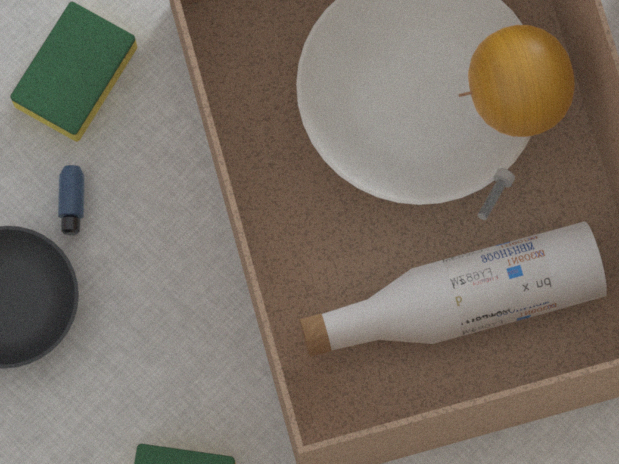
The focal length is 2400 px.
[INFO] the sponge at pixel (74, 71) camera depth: 1.88 m
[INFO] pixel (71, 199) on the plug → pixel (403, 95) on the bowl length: 0.27 m
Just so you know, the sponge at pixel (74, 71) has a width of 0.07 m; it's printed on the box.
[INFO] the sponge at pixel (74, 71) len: 0.1 m
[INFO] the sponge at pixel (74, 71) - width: 0.07 m
